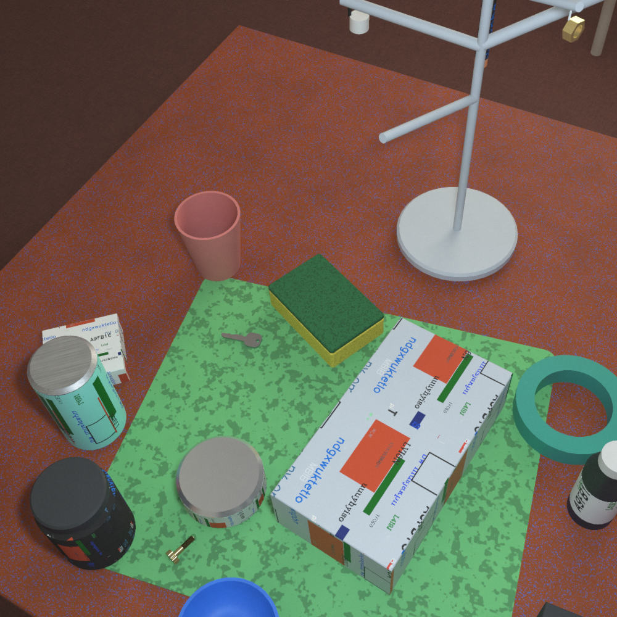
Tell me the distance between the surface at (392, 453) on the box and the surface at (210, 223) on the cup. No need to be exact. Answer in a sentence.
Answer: Measured point to point, the surface at (392, 453) on the box and the surface at (210, 223) on the cup are 37 cm apart.
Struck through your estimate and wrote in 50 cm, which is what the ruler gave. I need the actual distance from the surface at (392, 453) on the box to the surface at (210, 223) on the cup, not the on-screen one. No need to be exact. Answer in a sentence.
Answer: Going straight from the surface at (392, 453) on the box to the surface at (210, 223) on the cup covers 50 cm.
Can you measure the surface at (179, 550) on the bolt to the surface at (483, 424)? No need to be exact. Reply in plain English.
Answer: Straight-line distance, the surface at (179, 550) on the bolt to the surface at (483, 424): 42 cm.
